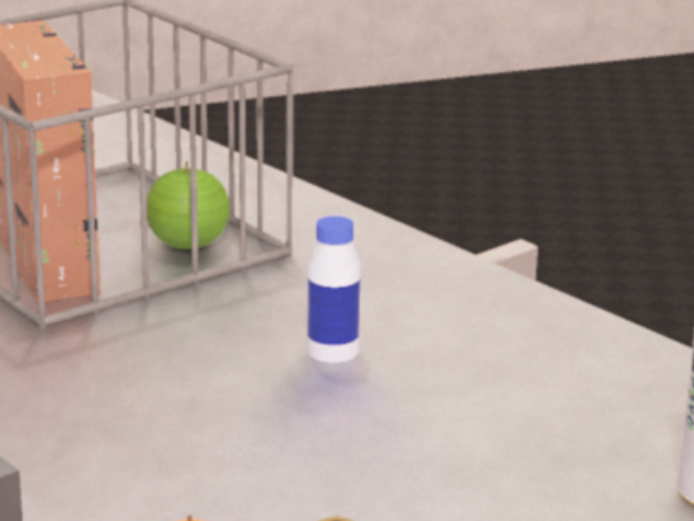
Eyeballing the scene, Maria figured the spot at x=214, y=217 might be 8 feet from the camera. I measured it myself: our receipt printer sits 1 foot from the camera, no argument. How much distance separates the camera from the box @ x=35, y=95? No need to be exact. 5 feet
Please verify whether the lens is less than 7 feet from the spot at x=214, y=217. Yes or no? yes
